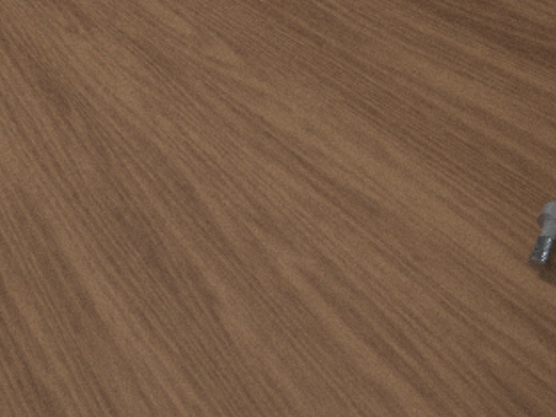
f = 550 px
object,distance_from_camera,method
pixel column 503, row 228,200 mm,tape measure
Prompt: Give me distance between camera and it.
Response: I'll go with the given 200 mm.

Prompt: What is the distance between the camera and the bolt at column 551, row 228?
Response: The camera is 184 mm from the bolt at column 551, row 228.

